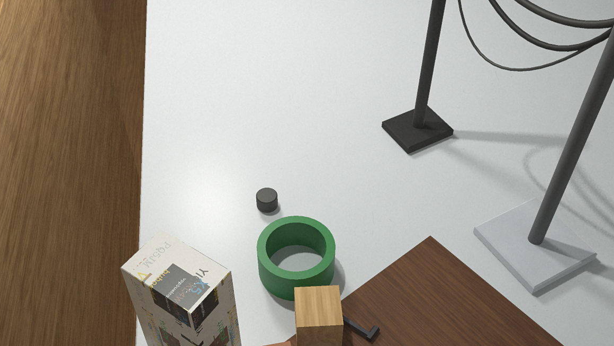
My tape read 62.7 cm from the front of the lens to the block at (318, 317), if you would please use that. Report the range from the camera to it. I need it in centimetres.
62.7
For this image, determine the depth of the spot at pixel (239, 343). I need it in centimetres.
64.1
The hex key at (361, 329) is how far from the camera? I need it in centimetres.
66.1
